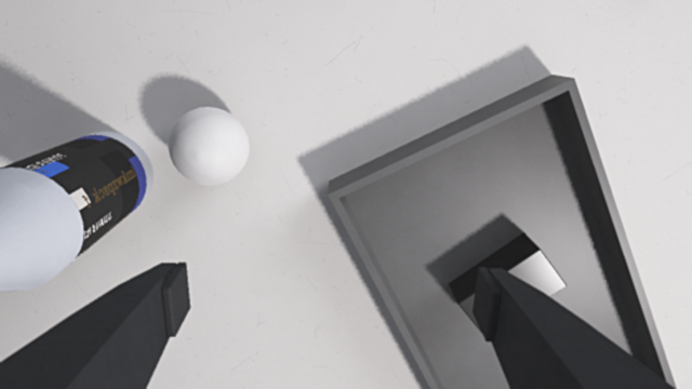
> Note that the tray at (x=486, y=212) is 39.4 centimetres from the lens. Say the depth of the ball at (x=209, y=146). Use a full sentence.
Seen from the camera, the ball at (x=209, y=146) lies at a depth of 32 centimetres.
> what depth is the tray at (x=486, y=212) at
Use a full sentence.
The scene depth at the tray at (x=486, y=212) is 39.4 centimetres.
